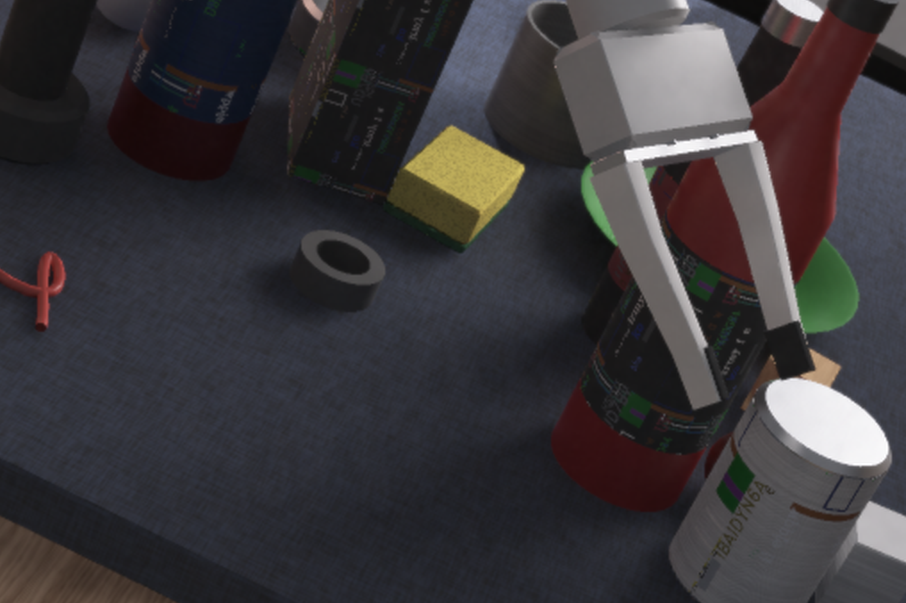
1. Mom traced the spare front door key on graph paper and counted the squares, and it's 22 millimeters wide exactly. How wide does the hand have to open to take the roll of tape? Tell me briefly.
Maybe 49 millimeters.
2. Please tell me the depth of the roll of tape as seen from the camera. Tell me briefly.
1247 millimeters.
